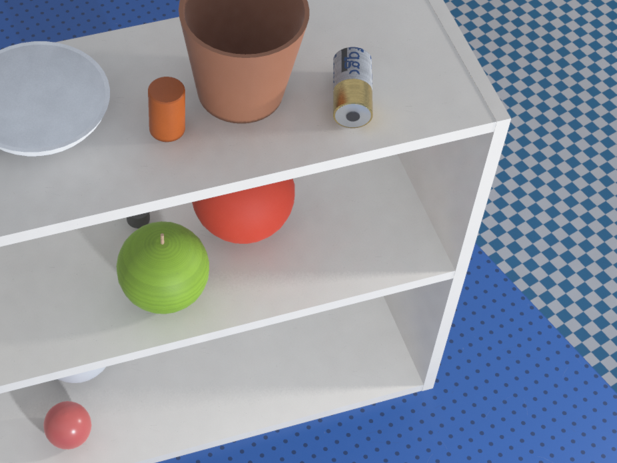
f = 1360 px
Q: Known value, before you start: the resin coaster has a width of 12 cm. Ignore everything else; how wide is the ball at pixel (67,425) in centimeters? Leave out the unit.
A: 3.9
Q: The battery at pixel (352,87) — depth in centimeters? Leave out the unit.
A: 88.5
